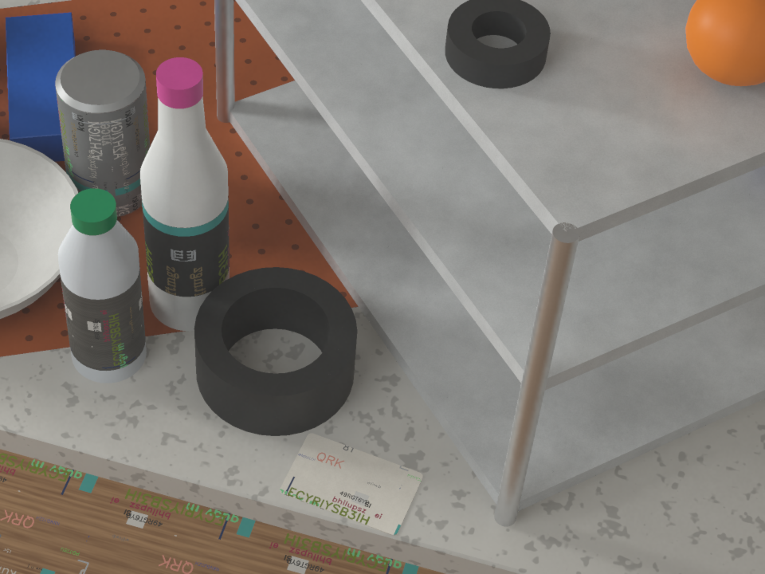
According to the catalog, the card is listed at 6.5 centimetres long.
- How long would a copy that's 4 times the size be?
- 26 centimetres
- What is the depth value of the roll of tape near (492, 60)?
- 75.7 centimetres
